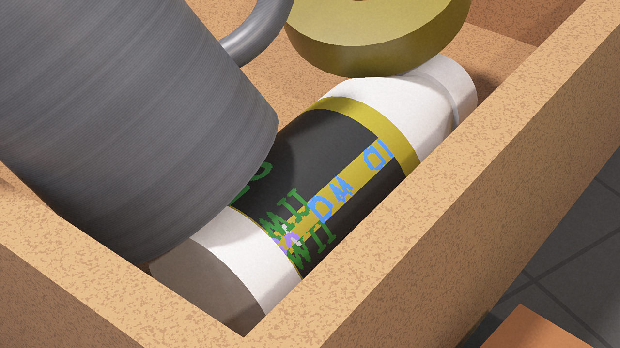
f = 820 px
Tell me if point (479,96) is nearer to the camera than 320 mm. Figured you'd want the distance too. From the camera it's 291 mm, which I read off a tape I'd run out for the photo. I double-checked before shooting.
Yes
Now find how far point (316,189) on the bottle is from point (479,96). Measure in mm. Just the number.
113
